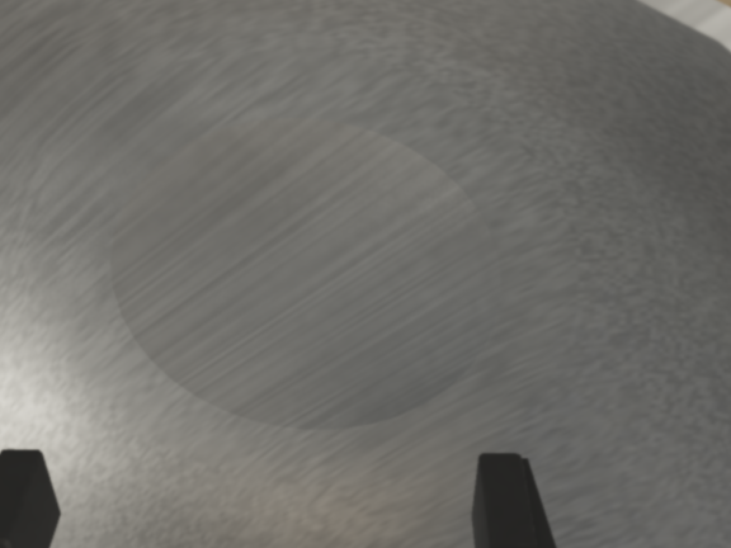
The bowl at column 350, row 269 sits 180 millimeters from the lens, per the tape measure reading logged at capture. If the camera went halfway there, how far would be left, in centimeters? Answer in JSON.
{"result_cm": 9}

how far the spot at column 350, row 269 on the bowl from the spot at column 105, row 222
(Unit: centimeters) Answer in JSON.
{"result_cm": 4.8}

